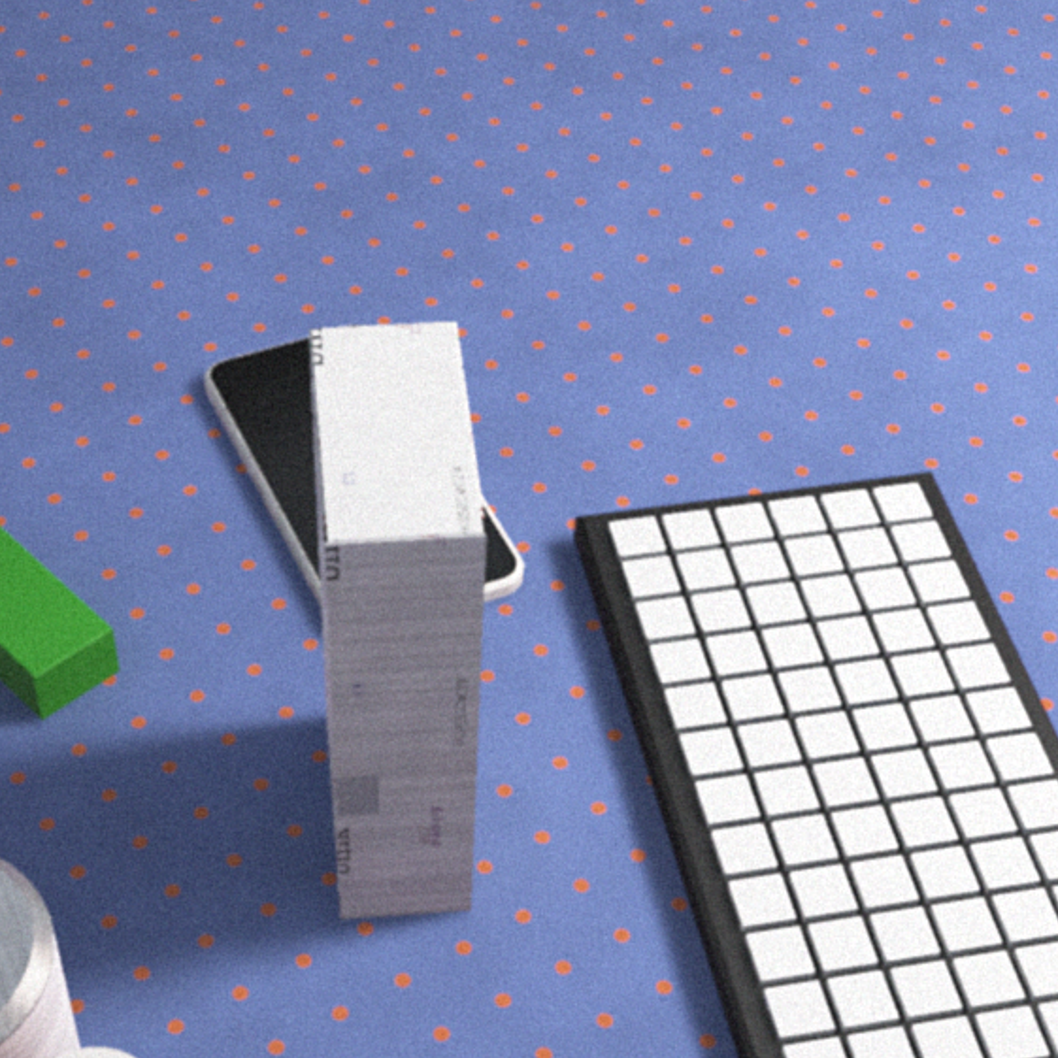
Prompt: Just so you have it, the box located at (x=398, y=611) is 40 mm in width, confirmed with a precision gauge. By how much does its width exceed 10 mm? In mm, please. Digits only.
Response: 30

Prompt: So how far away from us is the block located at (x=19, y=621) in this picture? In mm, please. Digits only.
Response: 685

